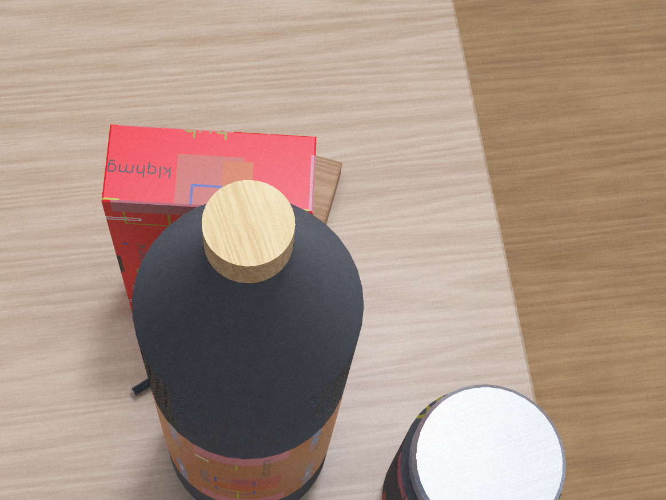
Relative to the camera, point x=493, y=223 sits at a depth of 0.744 meters.
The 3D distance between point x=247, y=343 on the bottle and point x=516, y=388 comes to 0.311 meters.
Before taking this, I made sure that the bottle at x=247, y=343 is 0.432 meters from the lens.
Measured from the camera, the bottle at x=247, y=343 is 0.432 meters away.
